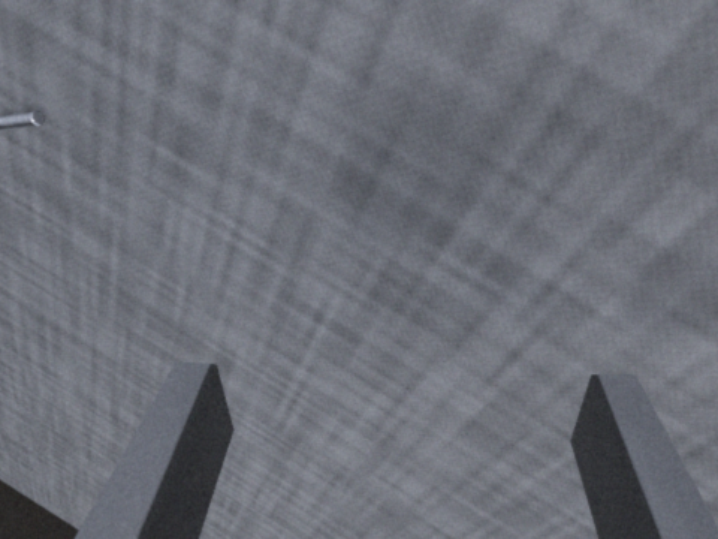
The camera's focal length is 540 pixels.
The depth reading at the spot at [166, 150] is 131 millimeters.
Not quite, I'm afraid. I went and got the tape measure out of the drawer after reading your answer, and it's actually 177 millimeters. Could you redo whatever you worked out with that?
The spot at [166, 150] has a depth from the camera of 177 millimeters.
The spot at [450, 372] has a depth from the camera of 183 millimeters.
